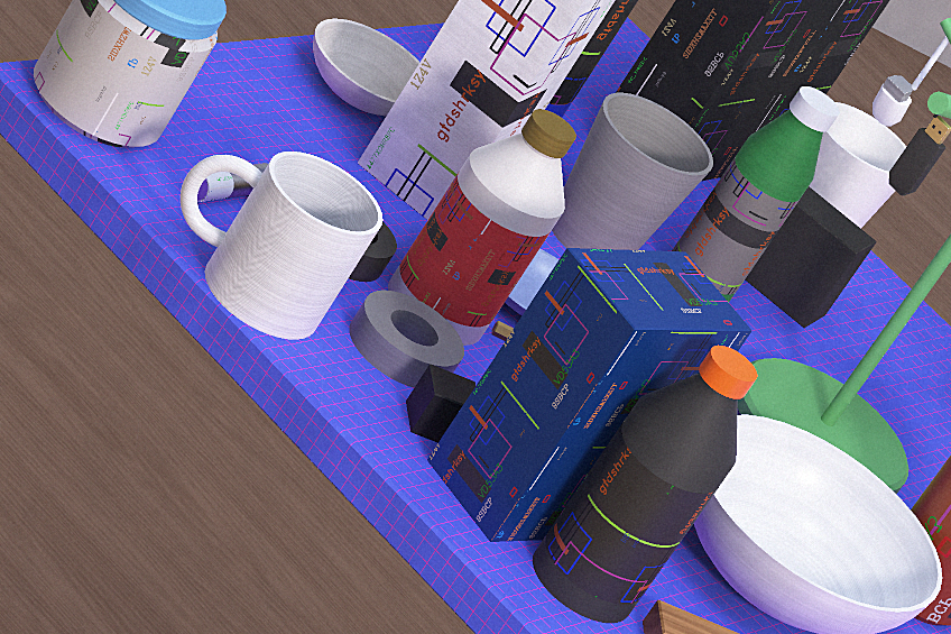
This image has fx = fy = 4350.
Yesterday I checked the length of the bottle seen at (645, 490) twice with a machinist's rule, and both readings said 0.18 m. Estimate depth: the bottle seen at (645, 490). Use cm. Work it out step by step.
Physical span ≈ 18.0 cm, as given
Opposite edges: (566, 606), (740, 353)
Span in pixels = sqrt((740 - 566)^2 + (606 - 353)^2) = 307 px
Distance = focal length * physical span / span in pixels = 4350 * 18.0 / 307 = 255.0 cm
